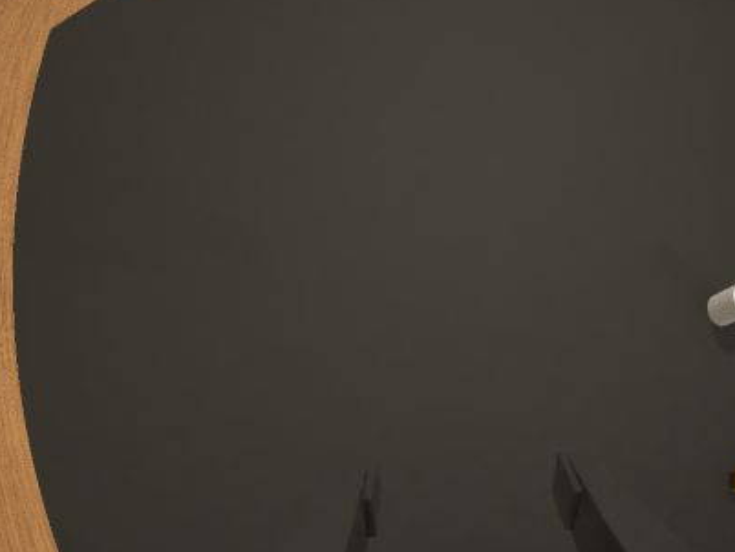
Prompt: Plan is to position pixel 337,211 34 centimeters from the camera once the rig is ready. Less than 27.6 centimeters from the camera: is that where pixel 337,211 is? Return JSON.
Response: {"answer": true}

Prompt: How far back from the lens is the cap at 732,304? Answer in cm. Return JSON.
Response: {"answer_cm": 17.1}

